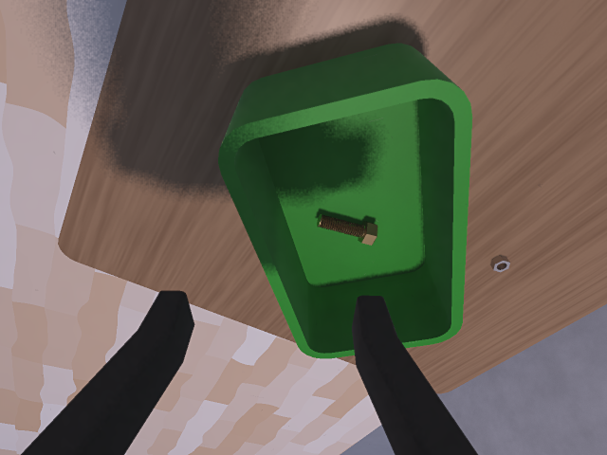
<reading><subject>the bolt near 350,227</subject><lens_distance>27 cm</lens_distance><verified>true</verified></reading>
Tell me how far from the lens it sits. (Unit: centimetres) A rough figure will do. 27 cm.
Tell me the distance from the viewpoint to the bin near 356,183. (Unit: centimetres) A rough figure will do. About 26 cm.
